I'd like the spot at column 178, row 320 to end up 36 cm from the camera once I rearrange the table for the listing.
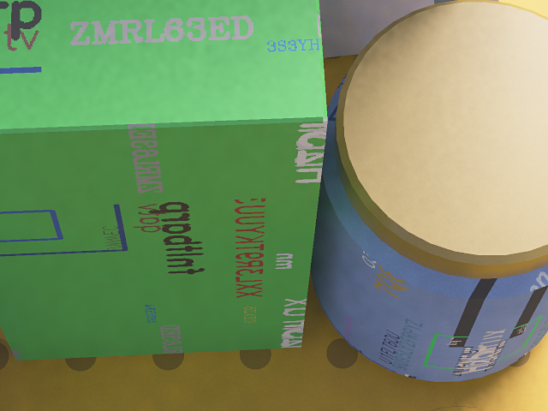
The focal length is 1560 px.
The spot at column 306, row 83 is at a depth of 36 cm.
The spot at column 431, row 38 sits 44 cm from the camera.
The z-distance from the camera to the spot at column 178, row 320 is 49 cm.
